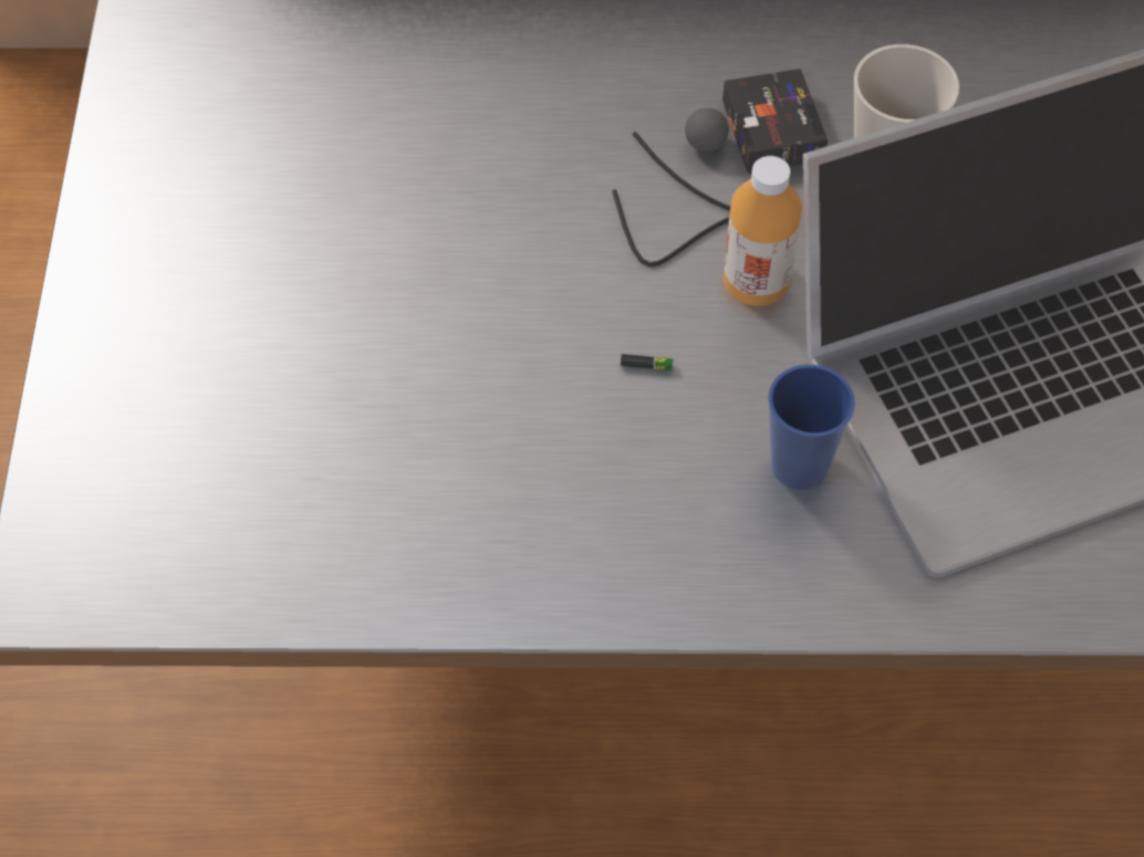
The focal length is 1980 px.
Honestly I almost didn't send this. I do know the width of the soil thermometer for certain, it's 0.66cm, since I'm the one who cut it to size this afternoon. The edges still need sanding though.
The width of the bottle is 6cm.
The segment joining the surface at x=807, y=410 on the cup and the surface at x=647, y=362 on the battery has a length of 15cm.
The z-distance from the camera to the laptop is 169cm.
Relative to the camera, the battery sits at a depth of 166cm.
